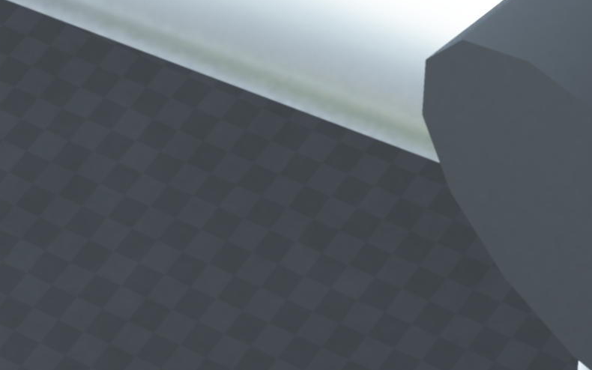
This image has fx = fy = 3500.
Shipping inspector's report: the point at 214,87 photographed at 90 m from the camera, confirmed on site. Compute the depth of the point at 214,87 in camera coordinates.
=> About 90 inches, going by the photo. Is 90 m a typo?
